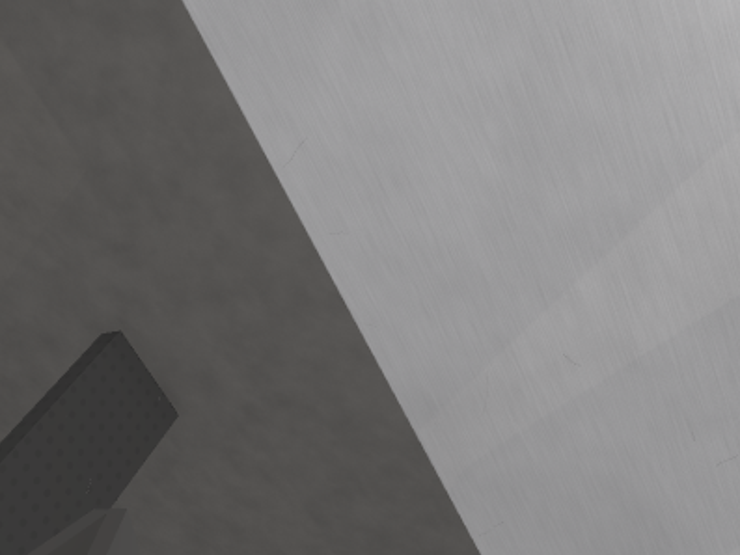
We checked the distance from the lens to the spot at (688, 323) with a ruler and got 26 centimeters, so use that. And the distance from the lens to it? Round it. 26 centimeters, as you mentioned.
